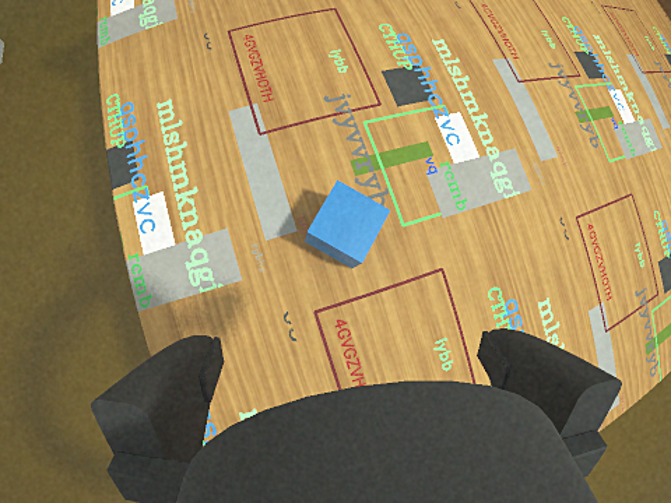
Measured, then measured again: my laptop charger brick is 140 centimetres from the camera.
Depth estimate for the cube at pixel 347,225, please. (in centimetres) 24.8 centimetres
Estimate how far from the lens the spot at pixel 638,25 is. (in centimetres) 39.3 centimetres
